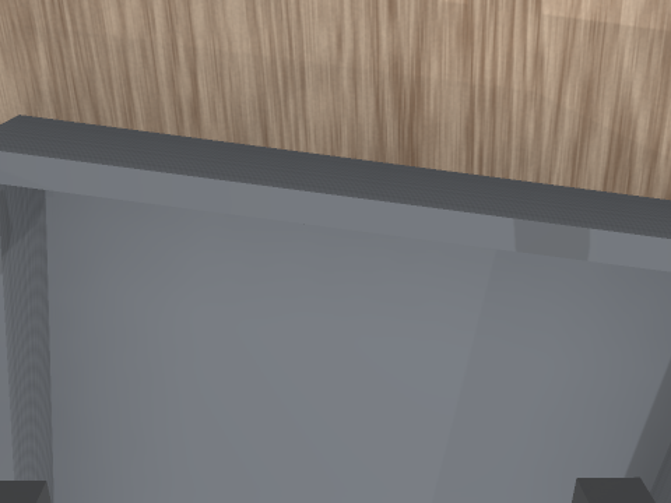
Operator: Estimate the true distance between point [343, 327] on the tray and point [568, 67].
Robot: 8 centimetres
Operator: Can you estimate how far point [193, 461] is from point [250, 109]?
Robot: 10 centimetres
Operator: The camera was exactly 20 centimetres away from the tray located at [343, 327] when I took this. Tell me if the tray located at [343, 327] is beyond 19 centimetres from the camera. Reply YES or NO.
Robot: YES
